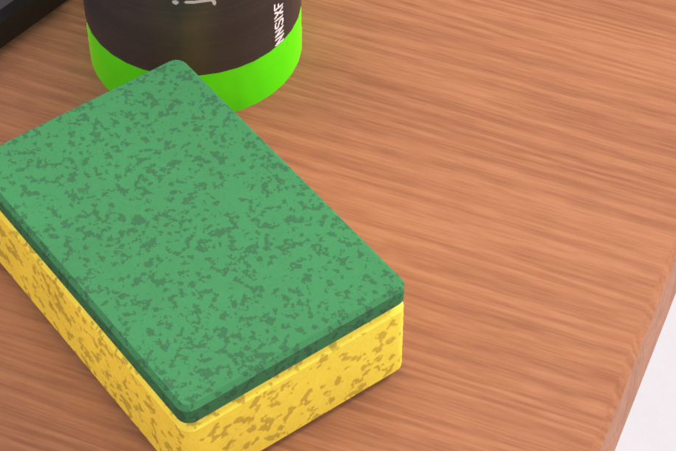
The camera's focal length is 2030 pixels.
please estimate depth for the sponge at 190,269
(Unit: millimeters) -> 441 mm
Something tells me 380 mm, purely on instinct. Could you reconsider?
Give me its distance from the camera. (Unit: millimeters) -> 441 mm
